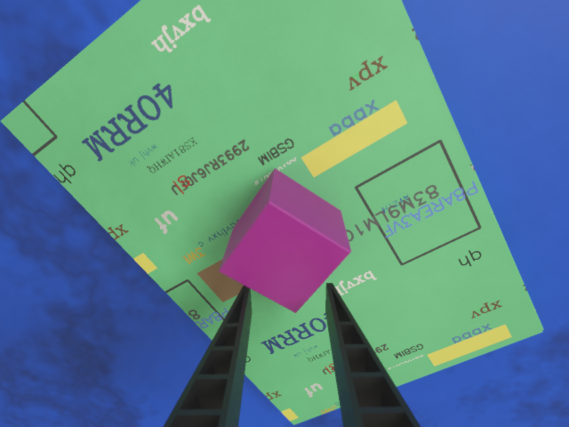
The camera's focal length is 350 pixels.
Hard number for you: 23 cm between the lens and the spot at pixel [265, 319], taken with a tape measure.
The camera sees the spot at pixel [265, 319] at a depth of 23 cm.
